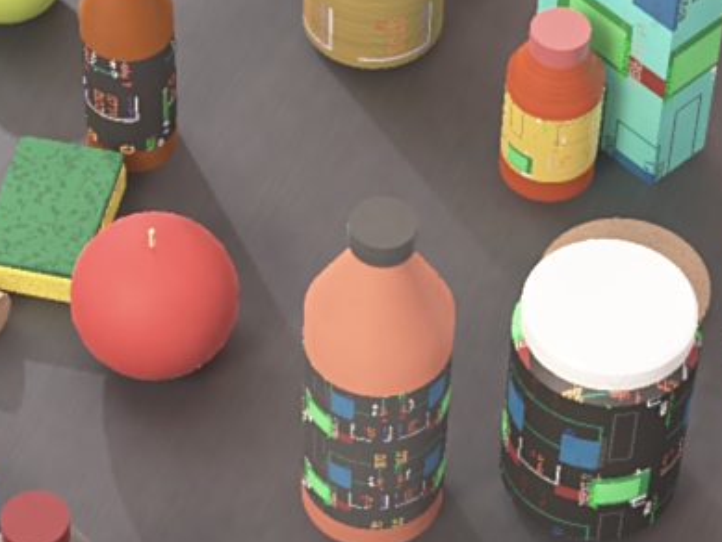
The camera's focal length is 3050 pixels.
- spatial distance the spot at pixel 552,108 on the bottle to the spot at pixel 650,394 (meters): 0.2
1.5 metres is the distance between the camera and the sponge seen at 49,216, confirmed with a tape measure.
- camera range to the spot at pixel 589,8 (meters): 1.5
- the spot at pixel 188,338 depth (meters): 1.4
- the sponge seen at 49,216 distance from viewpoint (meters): 1.5
